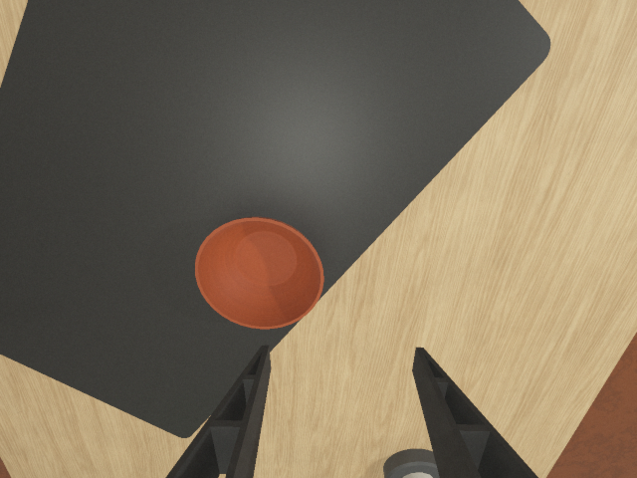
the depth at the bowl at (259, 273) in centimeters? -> ~34.3 cm
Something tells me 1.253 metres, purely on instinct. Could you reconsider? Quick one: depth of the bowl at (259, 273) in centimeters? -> ~34.3 cm
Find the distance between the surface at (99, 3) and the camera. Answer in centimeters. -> ~25 cm
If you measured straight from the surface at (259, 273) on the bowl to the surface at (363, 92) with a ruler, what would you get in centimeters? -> ~20.1 cm
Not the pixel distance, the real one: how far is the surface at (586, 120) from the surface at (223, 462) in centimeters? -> ~35.9 cm
